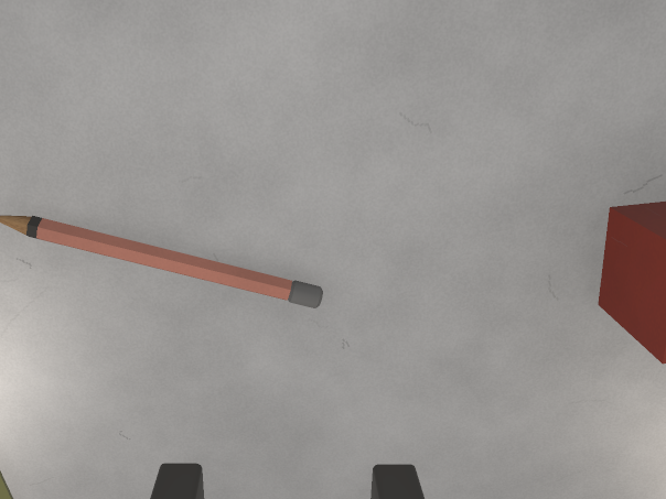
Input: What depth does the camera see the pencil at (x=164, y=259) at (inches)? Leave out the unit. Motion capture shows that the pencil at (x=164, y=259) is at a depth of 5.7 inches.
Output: 5.7
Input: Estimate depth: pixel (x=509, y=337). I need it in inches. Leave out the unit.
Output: 6.6
